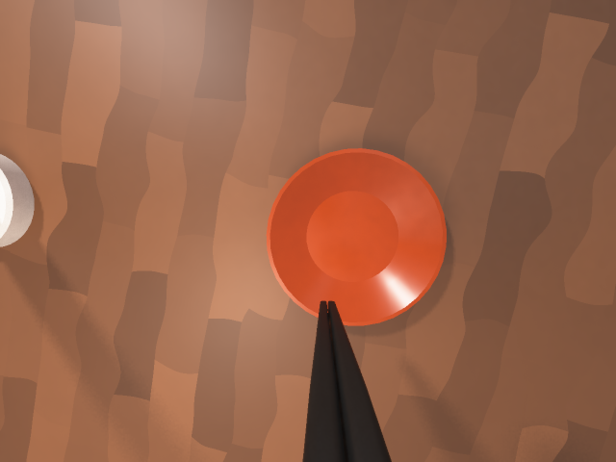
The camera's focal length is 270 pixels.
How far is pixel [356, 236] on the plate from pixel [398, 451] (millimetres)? 209mm
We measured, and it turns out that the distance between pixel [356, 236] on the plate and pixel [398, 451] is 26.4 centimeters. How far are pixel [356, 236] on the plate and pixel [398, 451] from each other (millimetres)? 264mm
